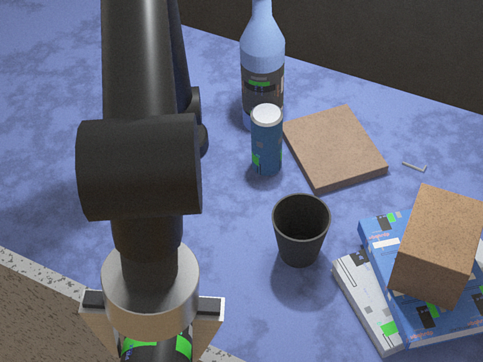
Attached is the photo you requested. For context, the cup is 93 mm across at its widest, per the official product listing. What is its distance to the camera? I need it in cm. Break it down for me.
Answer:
Actual size = 9.3 cm (given)
Endpoints: (275, 235), (330, 223)
Apparent size = sqrt((330 - 275)**2 + (235 - 223)**2) = 56 px
Focal length ~ 630 px
Depth = focal length * actual size / apparent size = 630 * 9.3 / 56 = 104.6 cm
